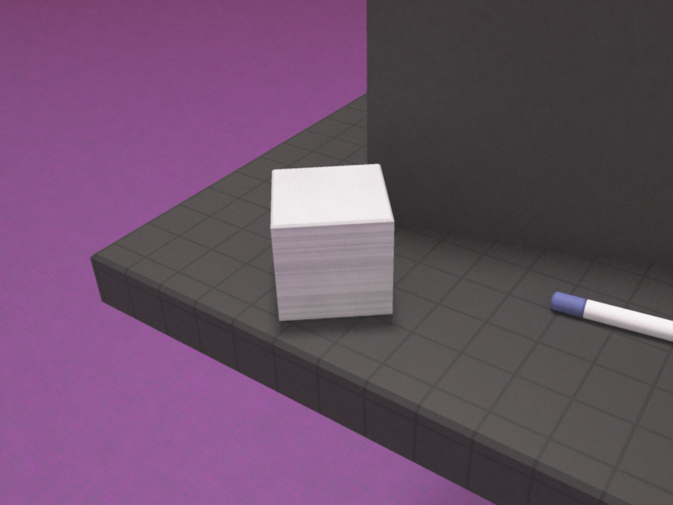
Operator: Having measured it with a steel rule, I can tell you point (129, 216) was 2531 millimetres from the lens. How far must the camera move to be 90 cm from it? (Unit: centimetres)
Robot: 163.1 cm
